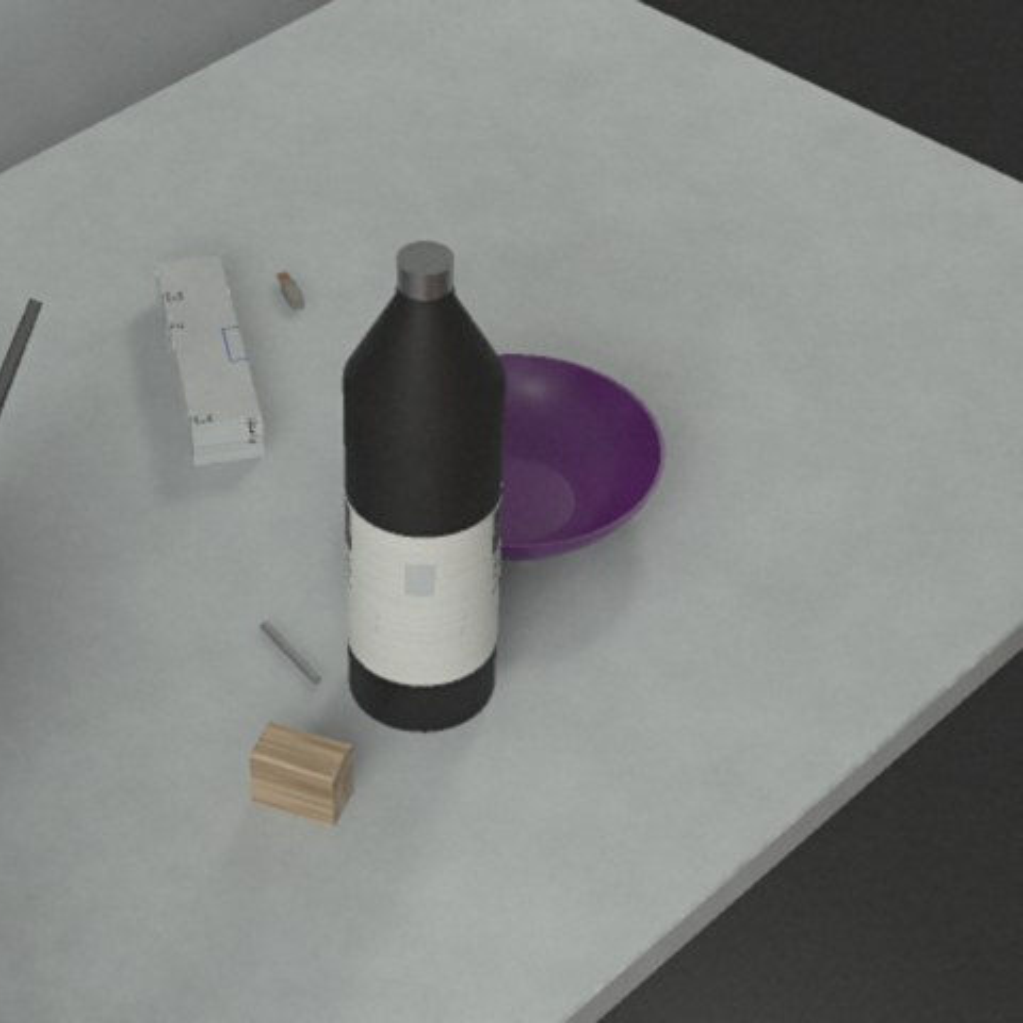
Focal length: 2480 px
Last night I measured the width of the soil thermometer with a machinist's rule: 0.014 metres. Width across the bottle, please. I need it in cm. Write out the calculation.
Distance from the camera ≈ 135.7 cm
Edge pixels: (346, 486), (501, 486)
Span in the image = 501 - 346 = 155 px
Physical span = distance from the camera × span in the image / focal length = 135.7 × 155 / 2480 = 8.5 cm
